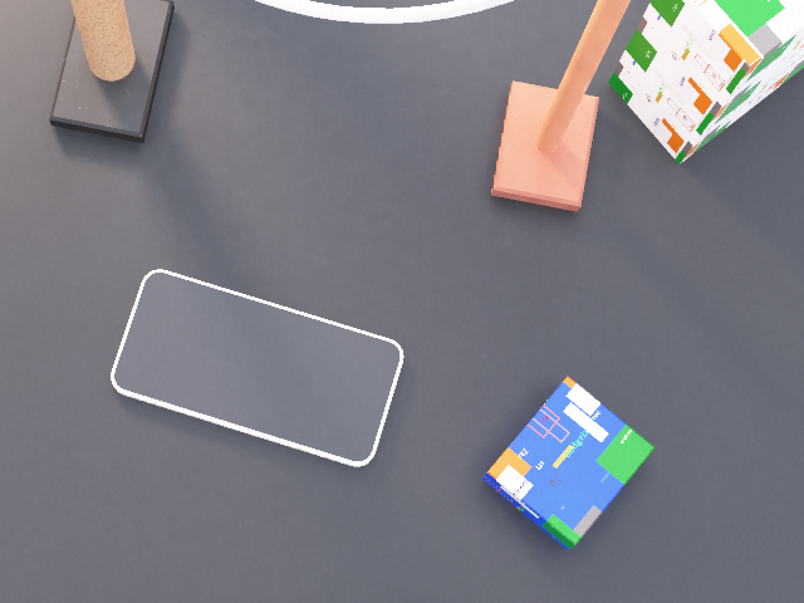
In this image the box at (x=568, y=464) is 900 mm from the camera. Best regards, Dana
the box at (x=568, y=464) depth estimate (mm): 900
